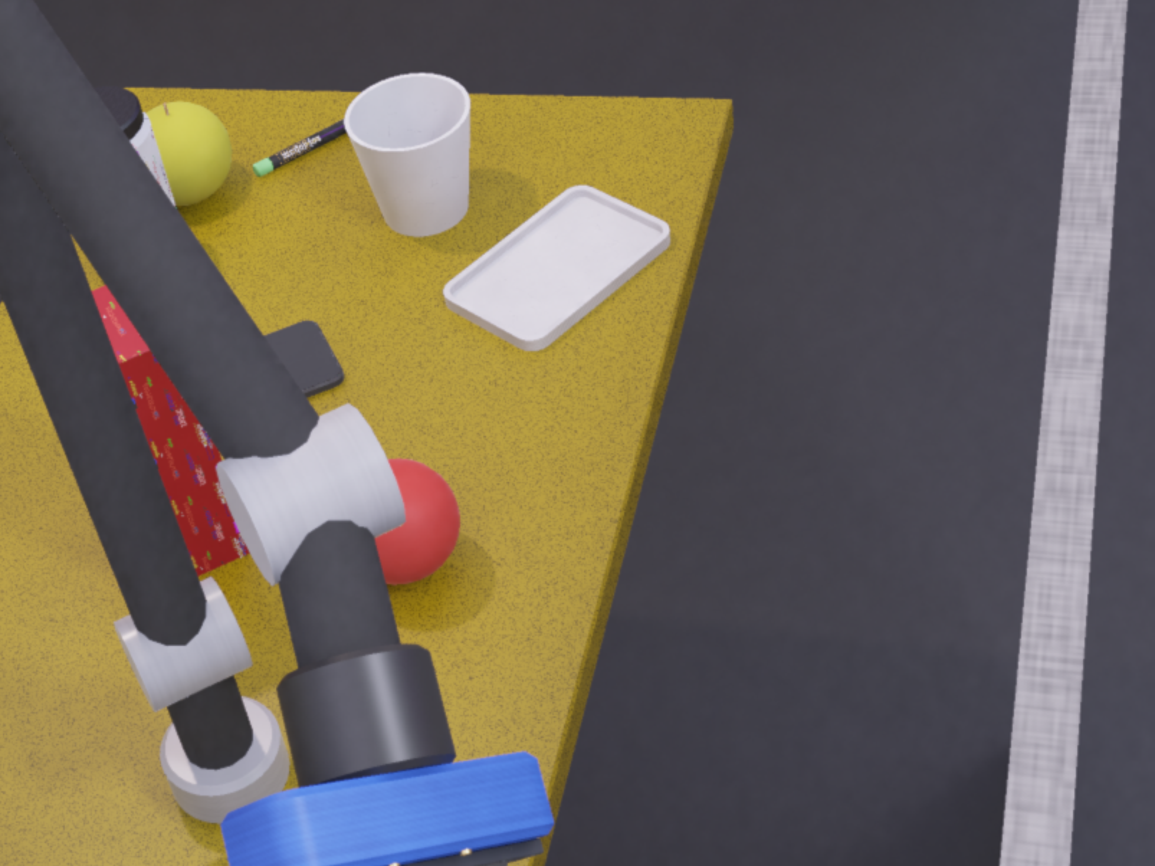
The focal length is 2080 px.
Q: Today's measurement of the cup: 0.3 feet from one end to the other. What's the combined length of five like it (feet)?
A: That comes to 1.5 feet.
